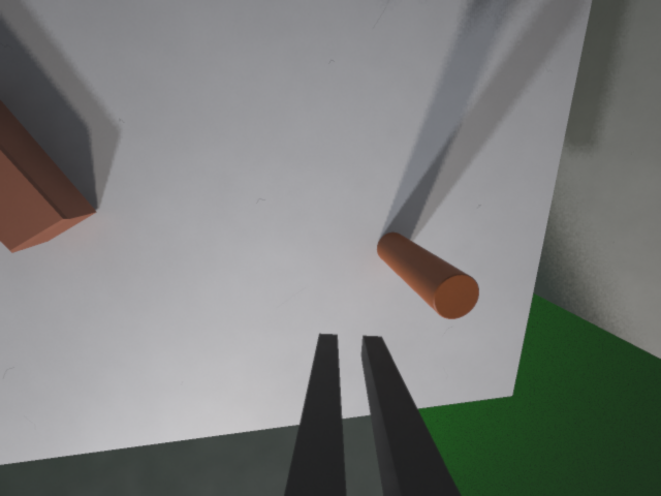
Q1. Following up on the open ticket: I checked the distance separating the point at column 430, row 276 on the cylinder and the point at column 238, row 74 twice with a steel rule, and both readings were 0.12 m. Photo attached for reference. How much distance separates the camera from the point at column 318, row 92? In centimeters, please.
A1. 13.8 centimeters

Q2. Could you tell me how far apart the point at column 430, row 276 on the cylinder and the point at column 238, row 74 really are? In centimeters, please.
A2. 12 centimeters

